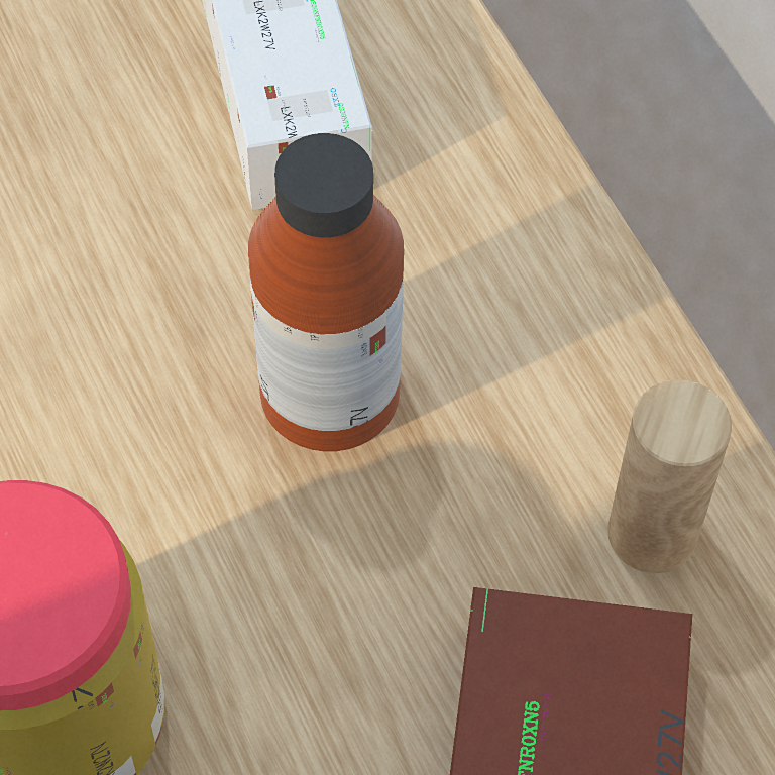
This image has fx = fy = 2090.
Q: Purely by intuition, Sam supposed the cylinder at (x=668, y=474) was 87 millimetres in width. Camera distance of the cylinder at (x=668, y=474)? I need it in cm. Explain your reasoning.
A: Actual size: about 3.0 cm
Edges: (622, 465), (714, 488)
Size in the image = sqrt((714 - 622)^2 + (488 - 465)^2) = 95 px
Distance = focal length * actual size / size in the image = 2090 * 3.0 / 95 = 66.0 cm
